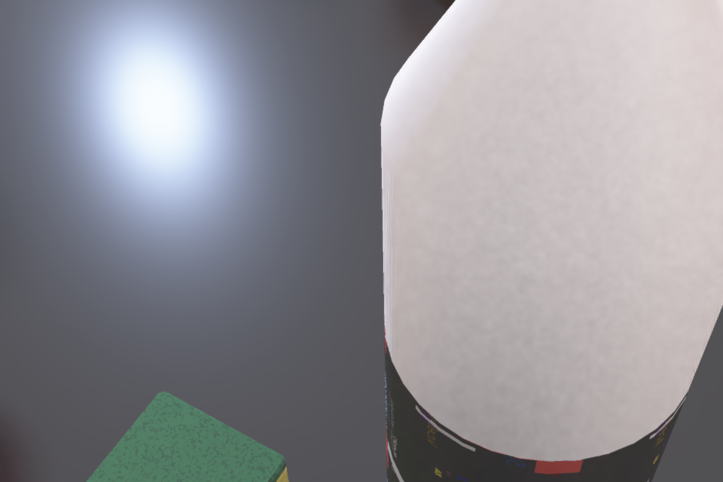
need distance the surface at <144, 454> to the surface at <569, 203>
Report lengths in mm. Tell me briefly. Taking depth into account, the surface at <144, 454> and the surface at <569, 203> are 262 millimetres apart.
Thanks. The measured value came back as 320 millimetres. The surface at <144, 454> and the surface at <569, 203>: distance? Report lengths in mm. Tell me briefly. Taking depth into account, the surface at <144, 454> and the surface at <569, 203> are 320 millimetres apart.
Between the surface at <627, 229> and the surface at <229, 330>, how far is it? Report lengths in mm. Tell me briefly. The distance from the surface at <229, 330> to the surface at <627, 229> is 372 millimetres.
